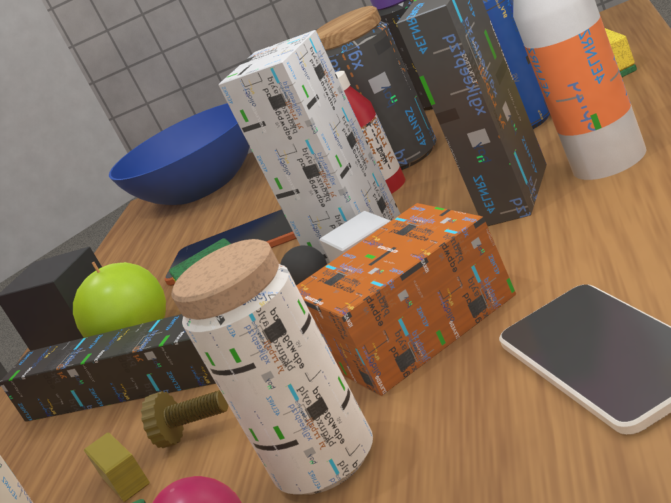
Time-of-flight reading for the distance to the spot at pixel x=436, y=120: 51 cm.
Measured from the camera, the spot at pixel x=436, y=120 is 51 cm away.
